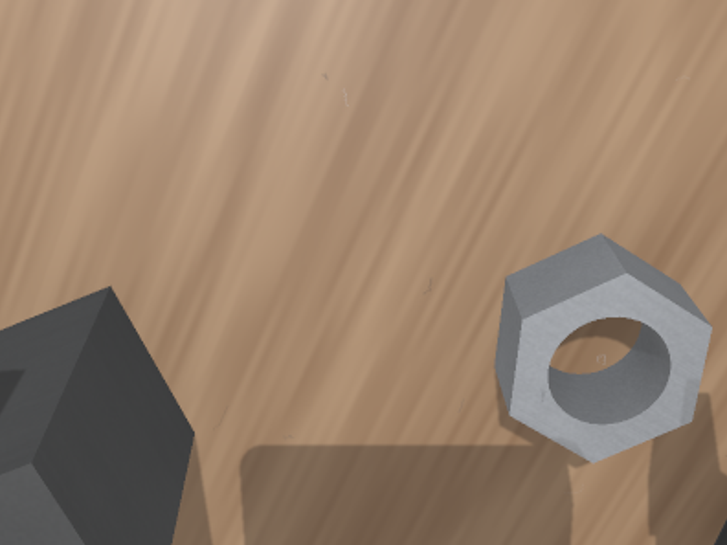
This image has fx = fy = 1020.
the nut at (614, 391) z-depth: 0.186m
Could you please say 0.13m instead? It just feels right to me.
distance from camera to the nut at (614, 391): 0.186m
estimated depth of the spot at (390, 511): 0.205m
